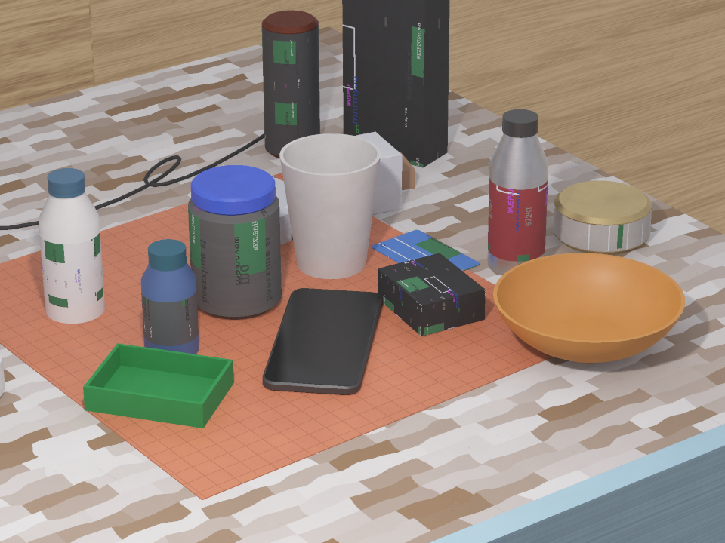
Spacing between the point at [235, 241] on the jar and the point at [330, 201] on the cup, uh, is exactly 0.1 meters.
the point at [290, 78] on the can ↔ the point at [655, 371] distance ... 0.5 meters
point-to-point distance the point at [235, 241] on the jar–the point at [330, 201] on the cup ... 0.1 meters
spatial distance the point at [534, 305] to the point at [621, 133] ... 2.3 meters
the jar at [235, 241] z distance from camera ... 1.8 meters
